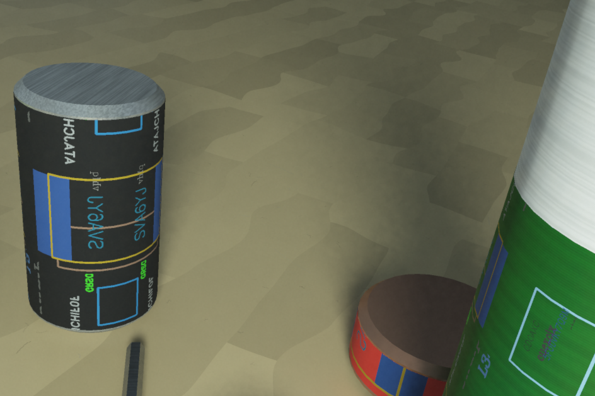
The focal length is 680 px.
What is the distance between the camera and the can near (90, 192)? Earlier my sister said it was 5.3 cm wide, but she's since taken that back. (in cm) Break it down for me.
Real span ≈ 6.3 cm
Edge pixels: (21, 197), (161, 197)
Apparent span = 161 - 21 = 140 px
Depth = focal length * real span / apparent span = 680 * 6.3 / 140 = 30.6 cm
